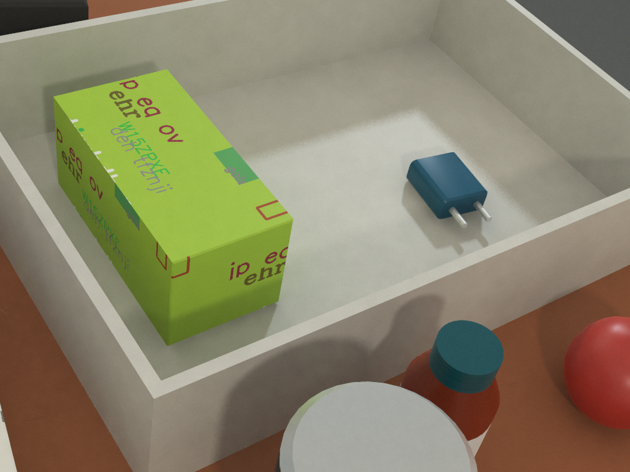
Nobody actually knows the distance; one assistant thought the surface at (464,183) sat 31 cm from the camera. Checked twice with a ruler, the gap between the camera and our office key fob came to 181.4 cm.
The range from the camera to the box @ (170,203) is 48.3 cm.
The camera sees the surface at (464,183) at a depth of 60.7 cm.
